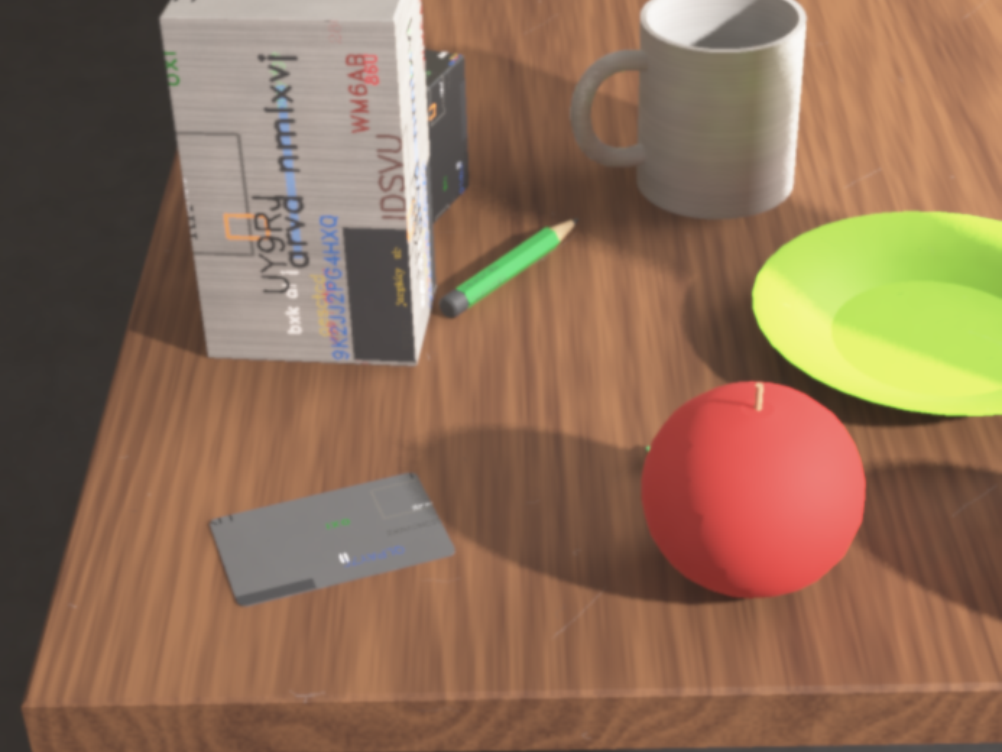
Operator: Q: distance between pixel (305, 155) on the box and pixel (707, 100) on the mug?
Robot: 21.5 cm
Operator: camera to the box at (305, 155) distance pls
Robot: 74.6 cm
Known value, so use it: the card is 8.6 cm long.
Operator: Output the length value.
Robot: 8.6 cm
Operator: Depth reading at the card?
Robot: 71.1 cm
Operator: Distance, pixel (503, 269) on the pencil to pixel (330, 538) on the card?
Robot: 19.3 cm
